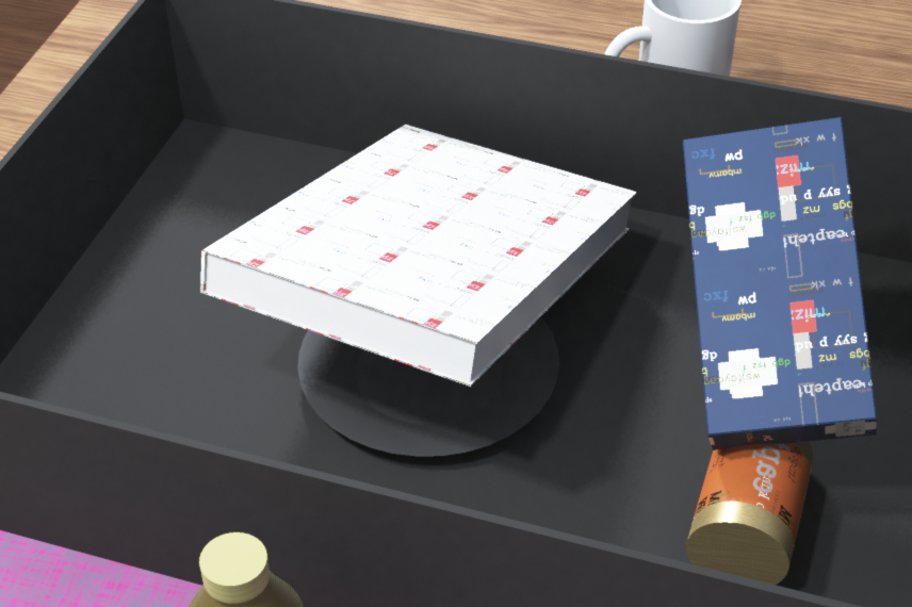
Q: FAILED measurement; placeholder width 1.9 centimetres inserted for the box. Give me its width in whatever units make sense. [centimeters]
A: Just about 8.8 centimetres.
